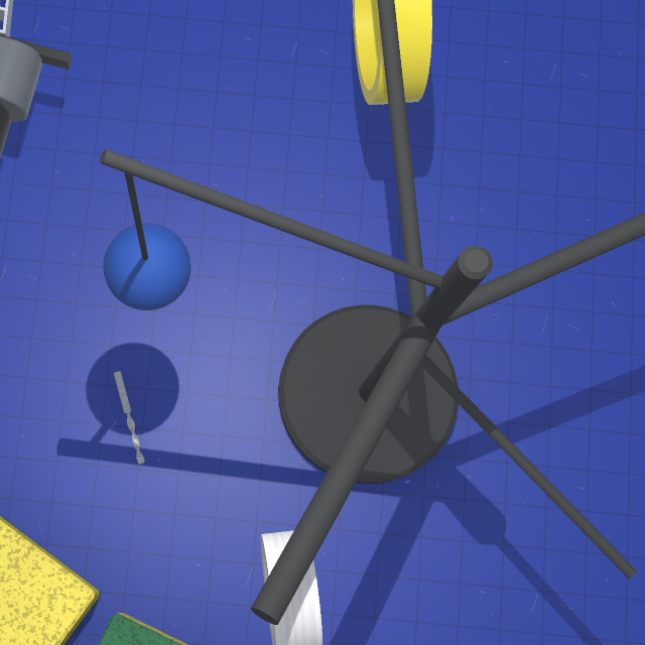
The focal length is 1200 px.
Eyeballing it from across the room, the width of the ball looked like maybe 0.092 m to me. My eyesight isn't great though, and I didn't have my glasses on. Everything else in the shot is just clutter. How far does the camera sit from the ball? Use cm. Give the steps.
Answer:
Physical size ~ 3.8 cm
Endpoints: (116, 236), (177, 297)
Size in the image = sqrt((177 - 116)**2 + (297 - 236)**2) = 86 px
Depth = focal length * physical size / size in the image = 1200 * 3.8 / 86 = 53.0 cm
